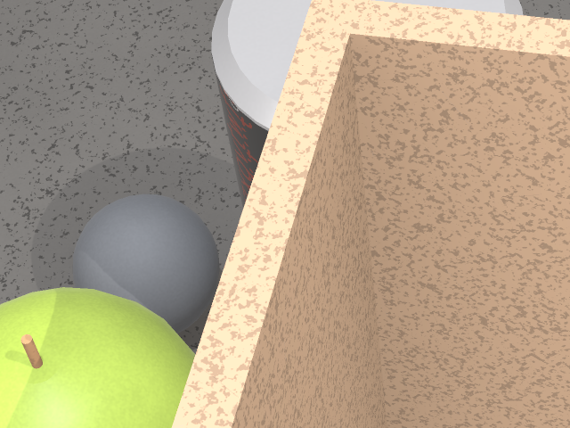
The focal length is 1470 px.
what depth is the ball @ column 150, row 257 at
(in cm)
38
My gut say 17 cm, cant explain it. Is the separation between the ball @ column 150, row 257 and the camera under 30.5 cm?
No
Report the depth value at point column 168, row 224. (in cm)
38.5
